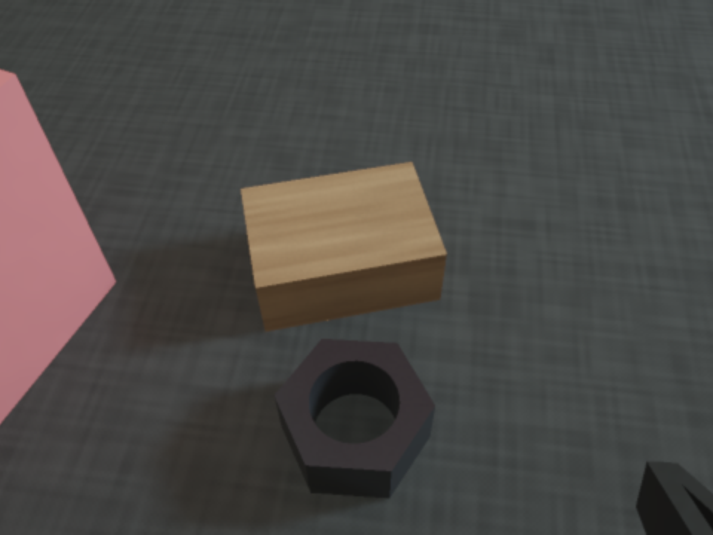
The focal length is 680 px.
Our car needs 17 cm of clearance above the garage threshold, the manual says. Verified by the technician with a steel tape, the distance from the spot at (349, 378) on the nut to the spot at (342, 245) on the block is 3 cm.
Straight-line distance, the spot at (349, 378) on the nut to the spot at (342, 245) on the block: 3 cm.
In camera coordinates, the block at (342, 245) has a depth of 15 cm.
